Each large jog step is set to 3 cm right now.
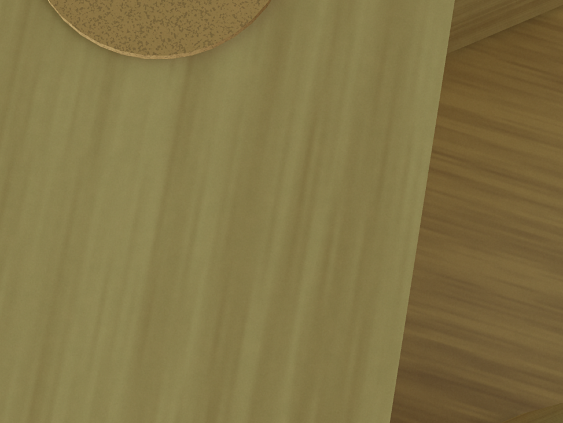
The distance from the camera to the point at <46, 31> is 47 cm.
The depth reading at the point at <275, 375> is 45 cm.
